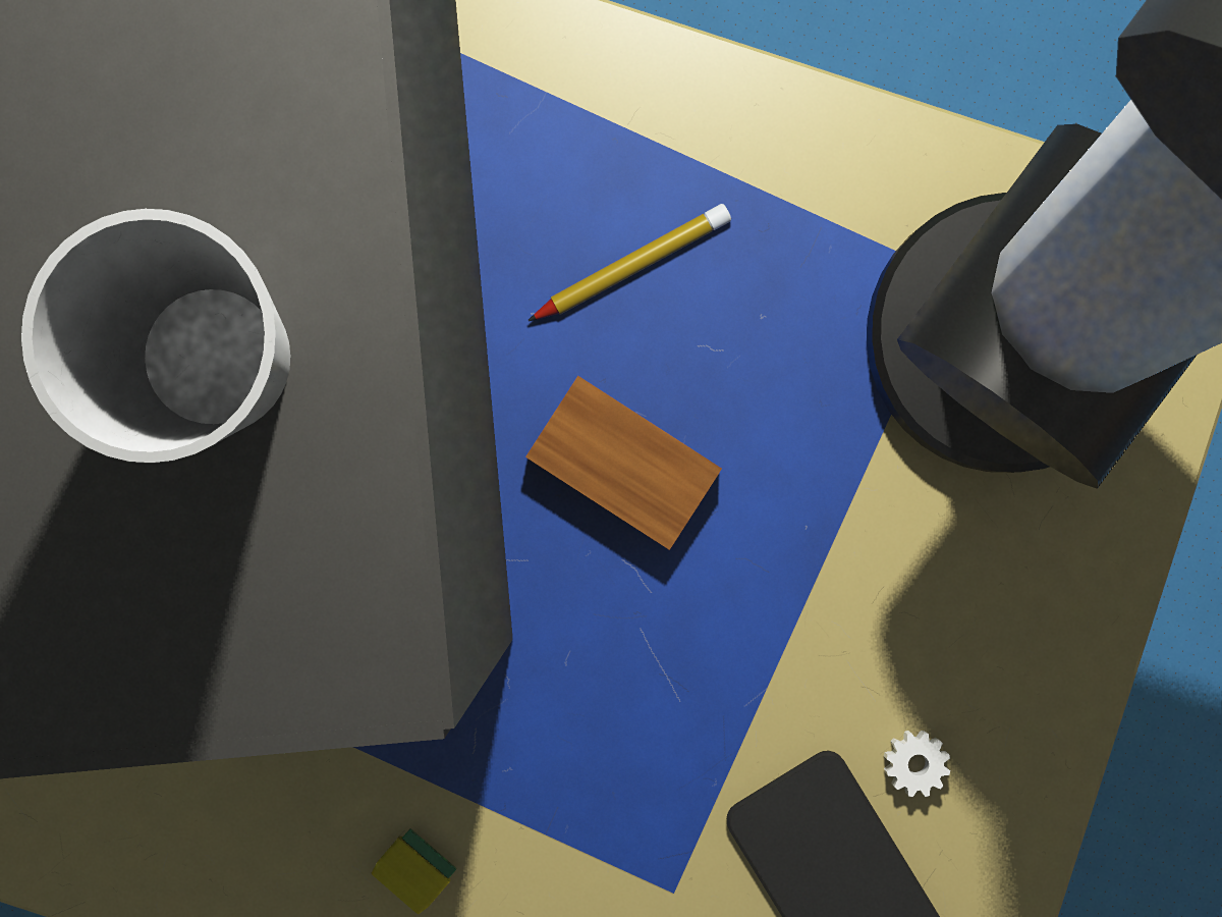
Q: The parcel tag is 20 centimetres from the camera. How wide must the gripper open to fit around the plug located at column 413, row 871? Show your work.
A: Depth ≈ 121.7 cm
Opposite edges: (388, 848), (439, 893)
Apparent span = √((439 - 388)² + (893 - 848)²) = 68 px
Focal length ≈ 2390 px
True span = depth × apparent span / focal length = 121.7 × 68 / 2390 = 3.5 cm
